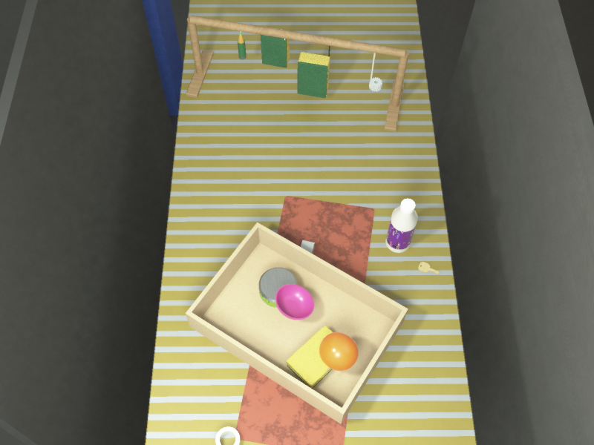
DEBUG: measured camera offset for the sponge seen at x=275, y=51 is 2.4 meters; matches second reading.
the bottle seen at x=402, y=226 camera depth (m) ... 2.08
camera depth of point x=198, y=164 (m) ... 2.39
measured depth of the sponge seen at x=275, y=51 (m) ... 2.4
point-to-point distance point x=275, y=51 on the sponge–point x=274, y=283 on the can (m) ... 0.84
